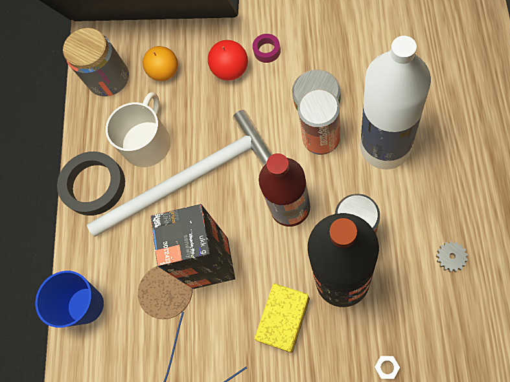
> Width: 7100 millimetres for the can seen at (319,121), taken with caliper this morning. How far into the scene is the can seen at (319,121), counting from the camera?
It's about 884 millimetres away.
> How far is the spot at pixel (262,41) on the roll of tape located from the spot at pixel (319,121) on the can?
I'd say 270 millimetres.
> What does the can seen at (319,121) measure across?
Roughly 62 millimetres. The 7100 millimetres figure must have the wrong number or unit.
